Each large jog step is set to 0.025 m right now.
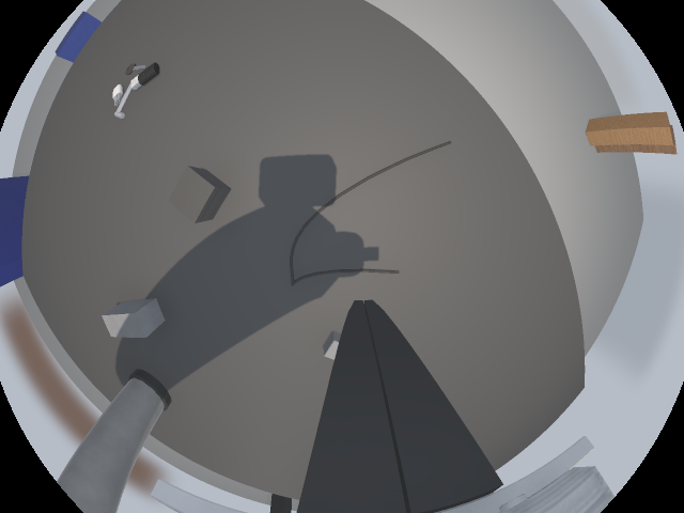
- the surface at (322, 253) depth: 0.222 m.
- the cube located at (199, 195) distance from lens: 0.163 m.
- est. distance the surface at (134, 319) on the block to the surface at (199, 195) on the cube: 0.172 m.
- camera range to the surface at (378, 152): 0.202 m.
